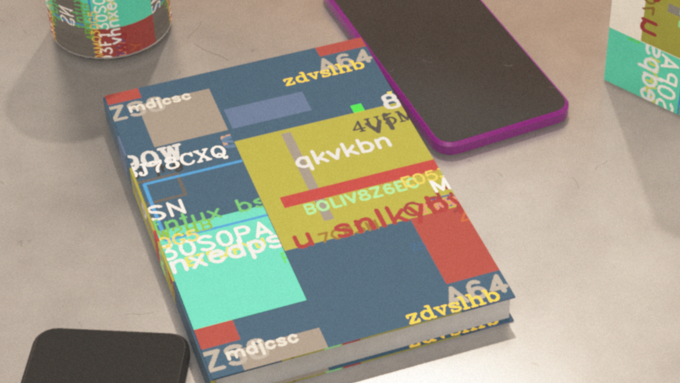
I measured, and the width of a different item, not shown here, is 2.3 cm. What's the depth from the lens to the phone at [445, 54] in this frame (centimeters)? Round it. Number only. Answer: 86
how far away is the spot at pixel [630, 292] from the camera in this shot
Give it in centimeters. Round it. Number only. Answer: 74
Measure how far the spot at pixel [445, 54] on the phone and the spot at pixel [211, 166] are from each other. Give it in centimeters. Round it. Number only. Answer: 15
